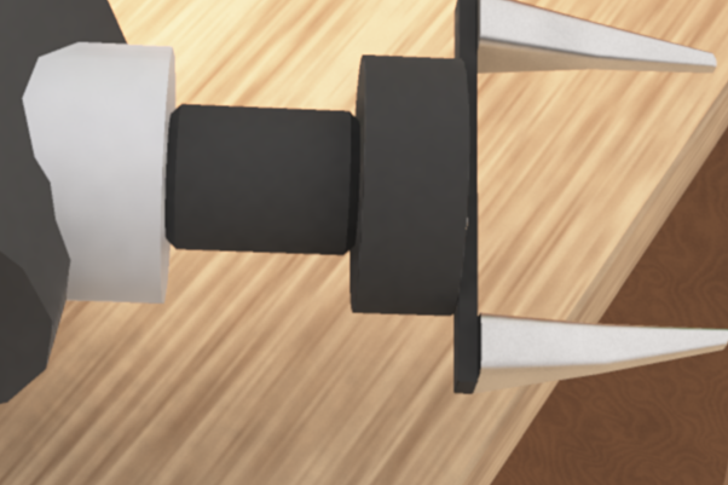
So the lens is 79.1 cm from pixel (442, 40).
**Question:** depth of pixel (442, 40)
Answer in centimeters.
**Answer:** 79.1 cm

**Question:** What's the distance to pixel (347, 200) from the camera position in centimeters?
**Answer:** about 57.5 cm

